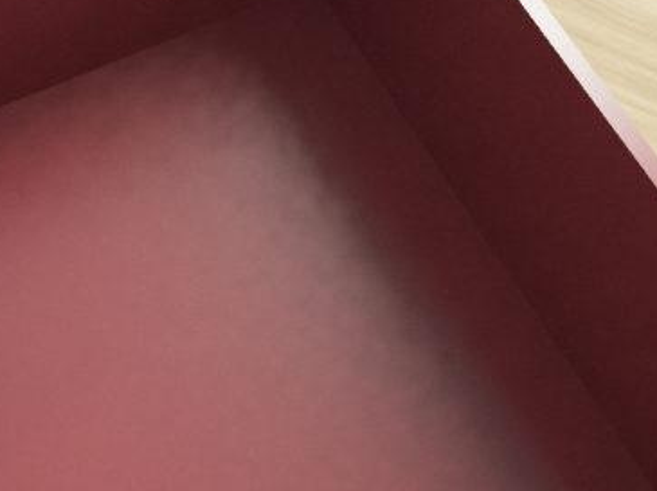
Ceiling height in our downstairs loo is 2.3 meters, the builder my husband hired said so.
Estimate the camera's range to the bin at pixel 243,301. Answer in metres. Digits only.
0.245
